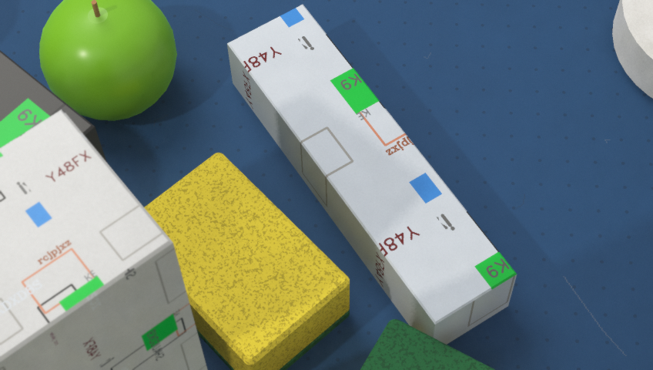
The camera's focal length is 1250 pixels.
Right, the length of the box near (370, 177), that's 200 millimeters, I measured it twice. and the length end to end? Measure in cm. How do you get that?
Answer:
Physical size ≈ 20.0 cm, as given
No estimate is needed, so the answer is 20.0 cm.
